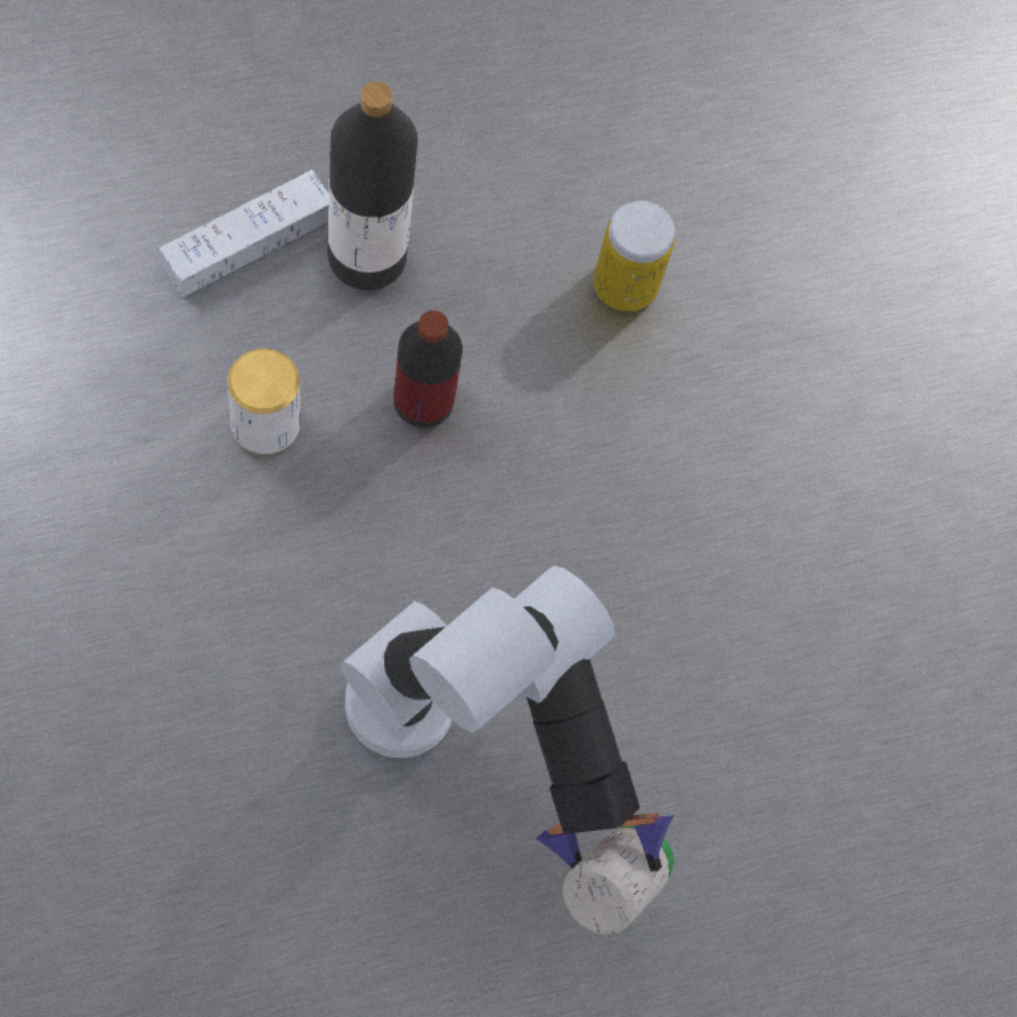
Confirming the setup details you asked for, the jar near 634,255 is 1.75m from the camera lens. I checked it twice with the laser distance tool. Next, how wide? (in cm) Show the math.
Depth ≈ 175.0 cm, as given
Edge pixels: (603, 245), (666, 266)
Size in the image = √((666 − 603)² + (266 − 245)²) = 66 px
Focal length ≈ 2020 px
Real size = depth × size in the image ÷ focal length = 175.0 × 66 ÷ 2020 = 5.7 cm
